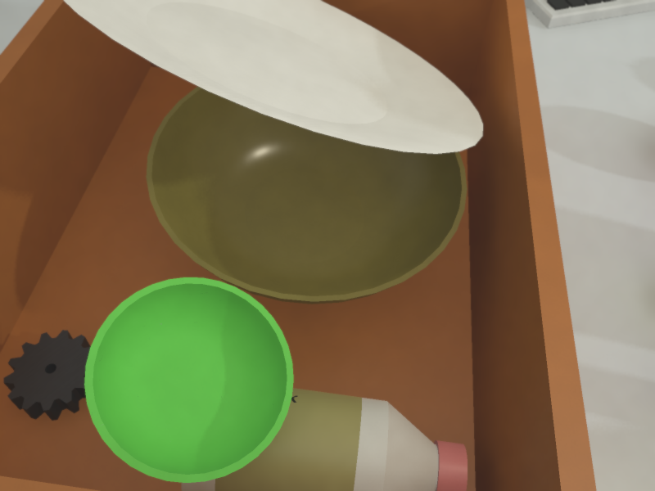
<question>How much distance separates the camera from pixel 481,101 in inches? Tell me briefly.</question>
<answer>Approximately 17 inches.</answer>
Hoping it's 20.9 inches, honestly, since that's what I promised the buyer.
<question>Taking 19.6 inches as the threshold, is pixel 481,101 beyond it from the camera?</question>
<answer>no</answer>
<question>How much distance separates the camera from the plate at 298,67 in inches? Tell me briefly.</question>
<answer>13.4 inches or so.</answer>
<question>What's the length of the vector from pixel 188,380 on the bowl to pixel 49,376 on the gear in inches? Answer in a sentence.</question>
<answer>The distance is about 4.3 inches.</answer>
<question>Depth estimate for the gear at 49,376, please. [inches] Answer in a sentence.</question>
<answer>The camera is 12.7 inches from the gear at 49,376.</answer>
